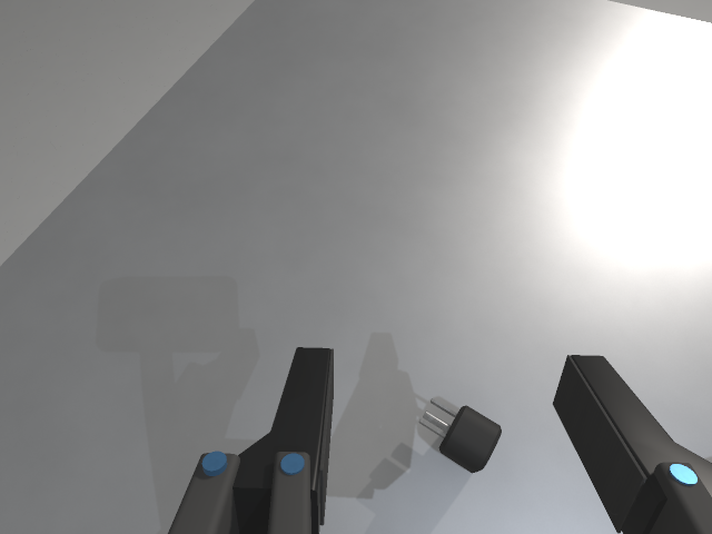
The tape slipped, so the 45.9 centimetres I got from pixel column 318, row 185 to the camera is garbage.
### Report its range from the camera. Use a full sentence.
Pixel column 318, row 185 is at a depth of 35.7 centimetres.

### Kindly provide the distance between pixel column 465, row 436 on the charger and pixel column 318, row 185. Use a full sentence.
A string stretched from pixel column 465, row 436 on the charger to pixel column 318, row 185 would measure 21.3 centimetres.

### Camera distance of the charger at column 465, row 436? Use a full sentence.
The charger at column 465, row 436 is at a depth of 23 centimetres.

